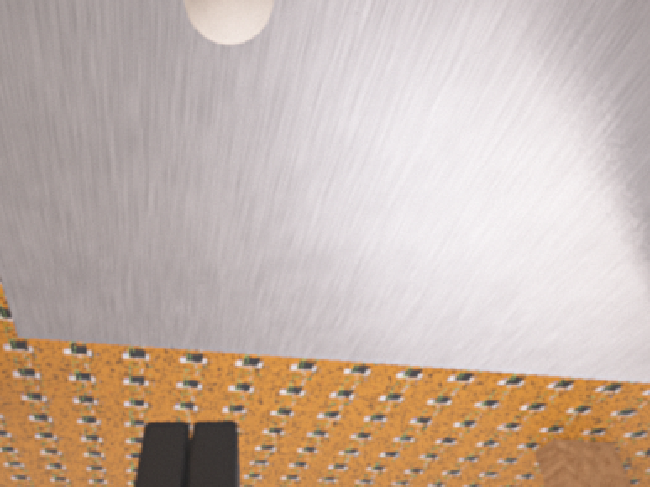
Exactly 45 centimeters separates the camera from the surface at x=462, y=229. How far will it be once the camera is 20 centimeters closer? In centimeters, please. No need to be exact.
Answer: That would be 25 centimeters.
